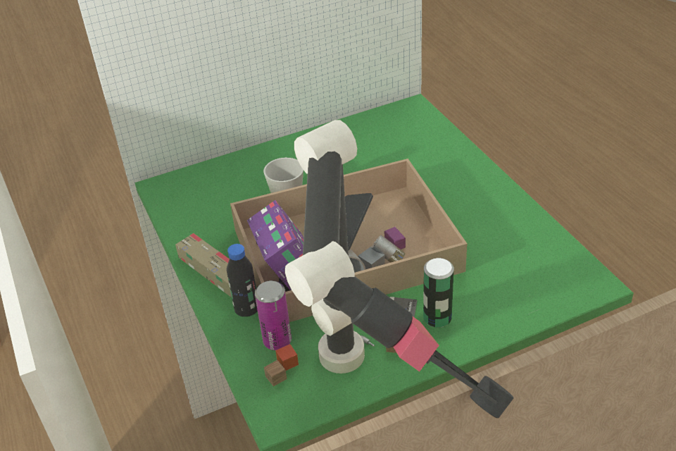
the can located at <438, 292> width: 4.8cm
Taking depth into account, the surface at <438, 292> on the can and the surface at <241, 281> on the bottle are 34.5cm apart.
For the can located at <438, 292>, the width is 4.8cm.
